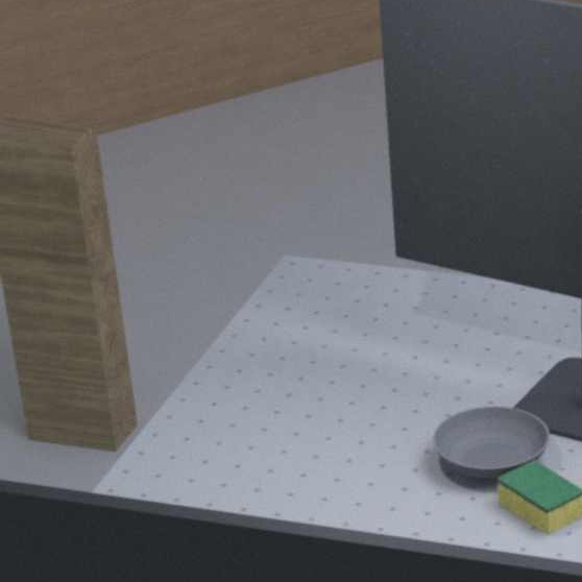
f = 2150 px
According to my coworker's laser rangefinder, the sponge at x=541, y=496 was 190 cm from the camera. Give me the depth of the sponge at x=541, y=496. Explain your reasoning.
Distance from the camera = 190.0 cm (your figure)
So the depth is 190.0 cm.
